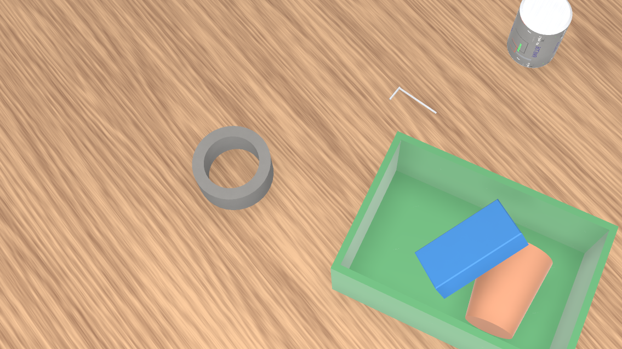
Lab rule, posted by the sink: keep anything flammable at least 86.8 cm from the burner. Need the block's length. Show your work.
Distance ≈ 103.1 cm
Opposite edges: (428, 276), (513, 221)
Span in the image = √((513 - 428)² + (276 - 221)²) = 101 px
Focal length ≈ 830 px
Actual span = distance · span in the image / focal length = 103.1 · 101 / 830 = 12.5 cm
